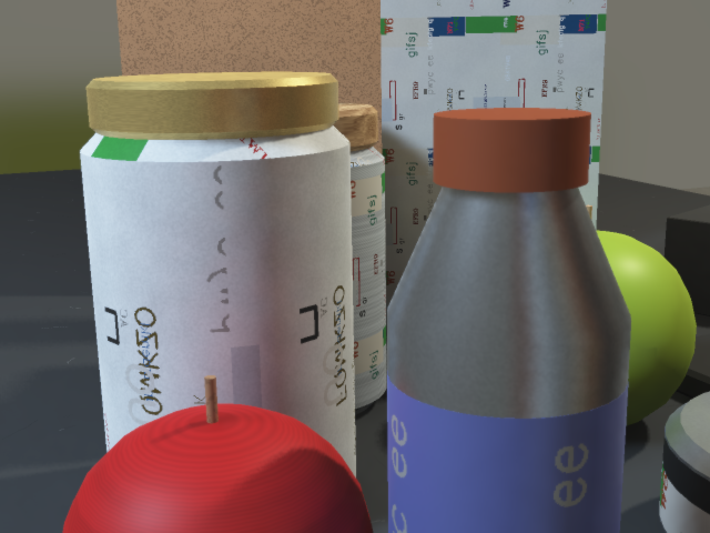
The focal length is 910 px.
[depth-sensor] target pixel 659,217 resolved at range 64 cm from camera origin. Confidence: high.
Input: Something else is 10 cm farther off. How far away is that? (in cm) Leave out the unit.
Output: 74
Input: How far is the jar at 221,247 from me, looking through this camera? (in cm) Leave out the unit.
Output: 20.4
